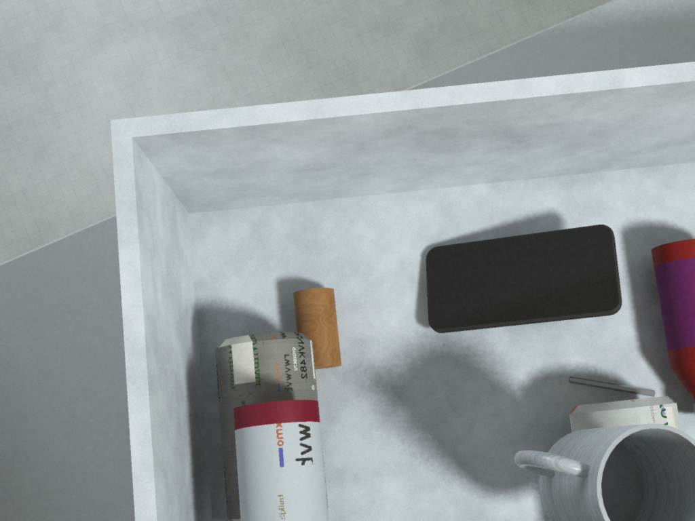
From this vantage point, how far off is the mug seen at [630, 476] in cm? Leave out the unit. 69.8
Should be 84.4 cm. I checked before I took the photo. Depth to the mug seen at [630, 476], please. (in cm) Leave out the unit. 84.4
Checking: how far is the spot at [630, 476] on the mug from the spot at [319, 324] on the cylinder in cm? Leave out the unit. 31.9
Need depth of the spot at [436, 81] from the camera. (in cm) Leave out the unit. 102.6
